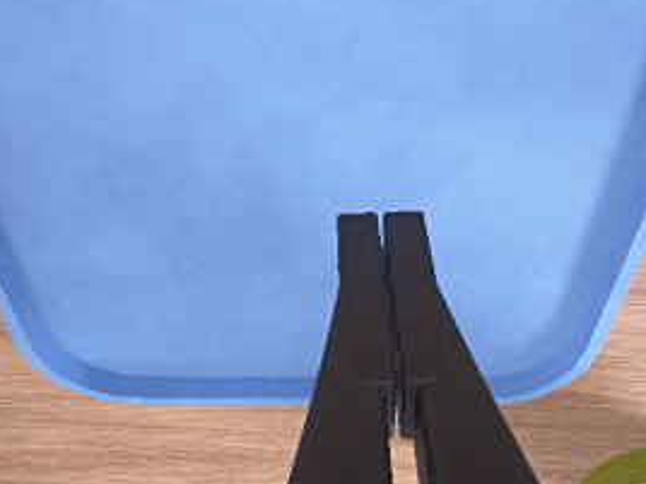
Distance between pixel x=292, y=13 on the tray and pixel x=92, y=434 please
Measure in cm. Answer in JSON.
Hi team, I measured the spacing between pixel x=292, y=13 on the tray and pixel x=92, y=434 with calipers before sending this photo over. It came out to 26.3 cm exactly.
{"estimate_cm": 26.3}

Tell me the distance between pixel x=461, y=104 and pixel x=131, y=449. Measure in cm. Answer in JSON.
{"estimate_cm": 26.6}

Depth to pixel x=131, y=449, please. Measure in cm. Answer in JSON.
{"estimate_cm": 36.8}

